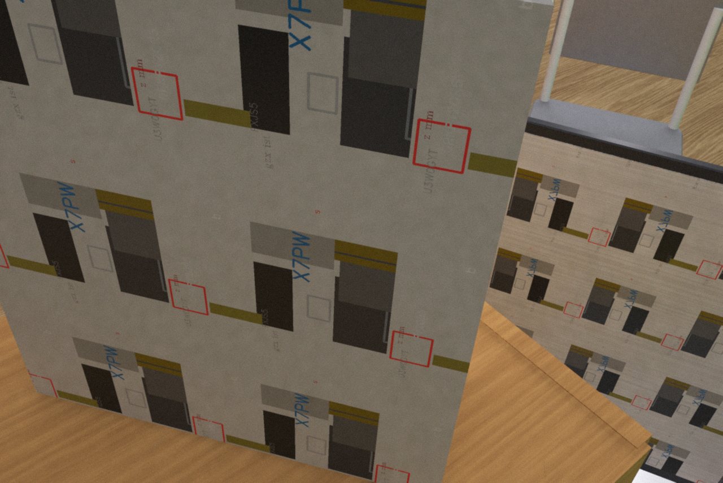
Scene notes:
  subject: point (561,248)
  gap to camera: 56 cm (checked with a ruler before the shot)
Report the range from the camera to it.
56 cm
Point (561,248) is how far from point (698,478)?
approximately 27.5 cm
